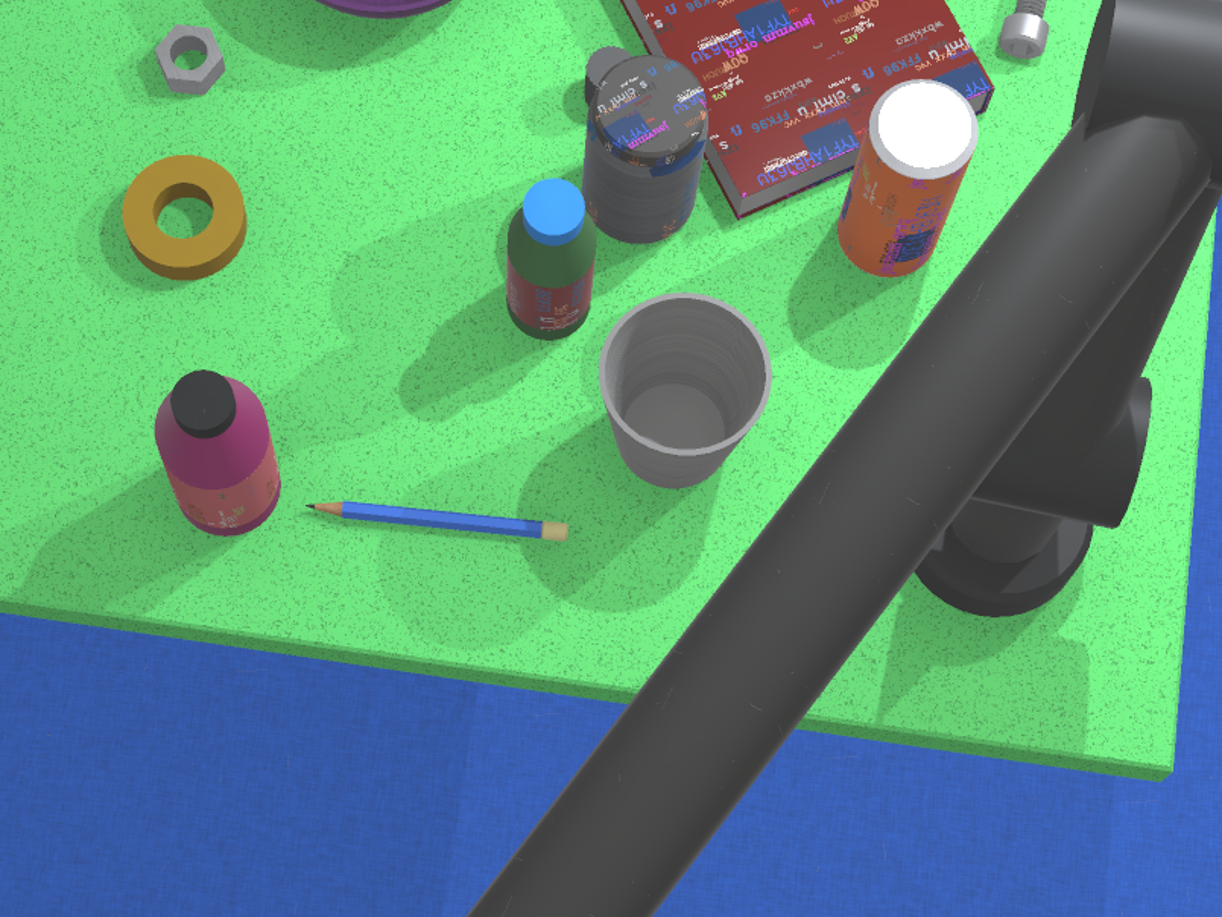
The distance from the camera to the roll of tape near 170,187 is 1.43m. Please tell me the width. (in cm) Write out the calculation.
Depth ≈ 143.0 cm (from the question)
Opposite edges: (129, 236), (242, 198)
Apparent size = sqrt((242 - 129)^2 + (236 - 198)^2) = 119 px
Focal length ≈ 2720 px
True size = depth * apparent size / focal length = 143.0 * 119 / 2720 = 6.3 cm
